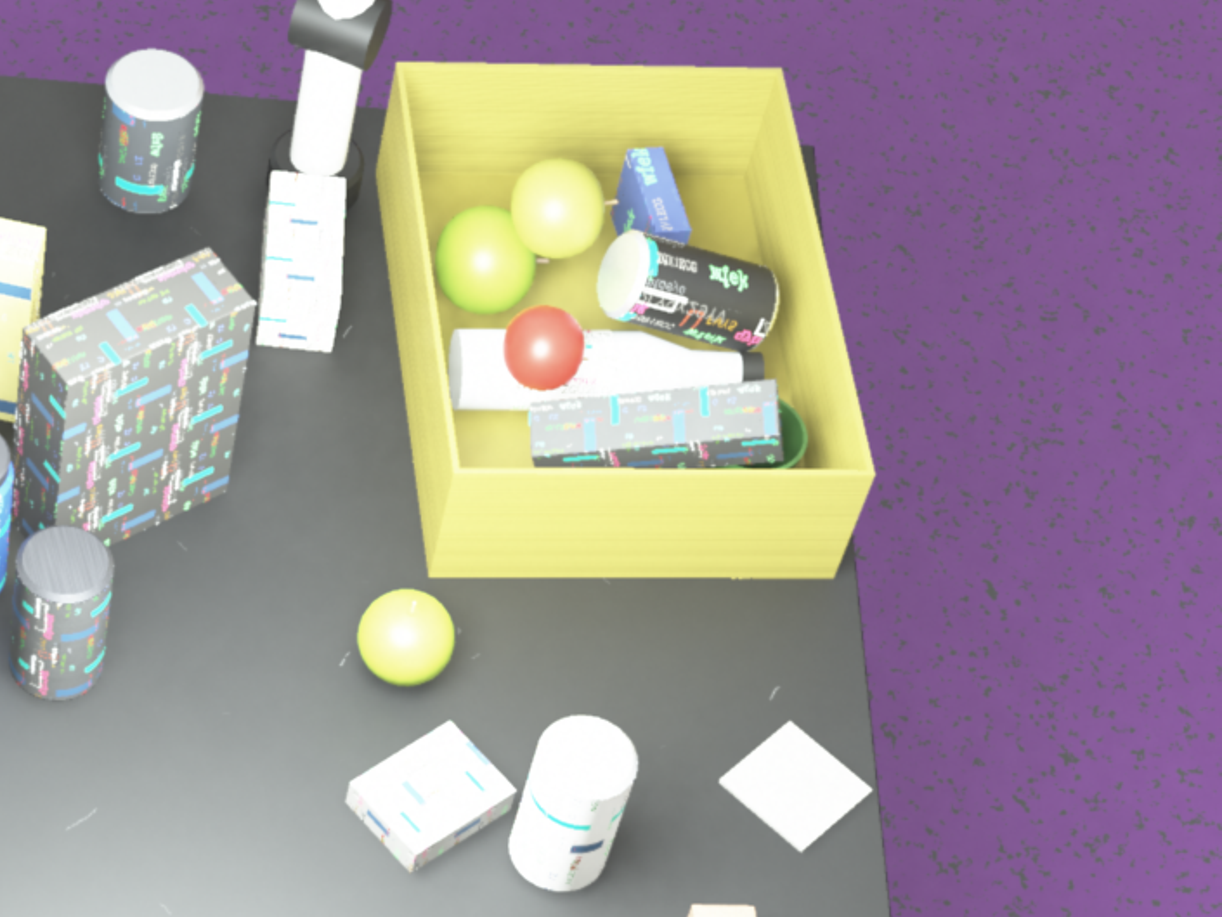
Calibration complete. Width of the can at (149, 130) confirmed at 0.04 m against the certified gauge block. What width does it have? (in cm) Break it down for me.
Real size ≈ 4.0 cm (as stated)
Answer: 4.0 cm
